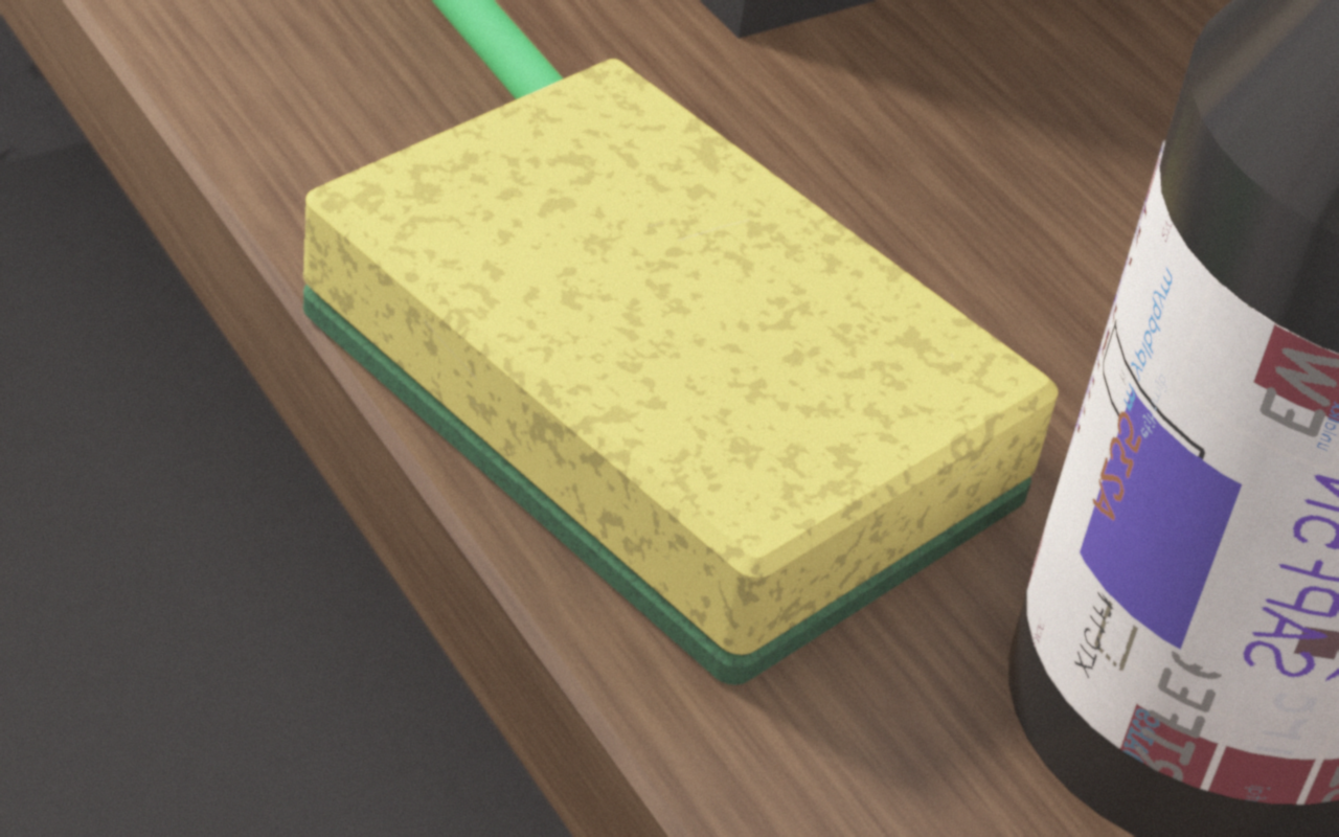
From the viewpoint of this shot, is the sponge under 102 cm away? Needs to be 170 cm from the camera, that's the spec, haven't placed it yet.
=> Yes.
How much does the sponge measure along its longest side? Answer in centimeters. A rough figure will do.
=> My estimate is 11 cm.
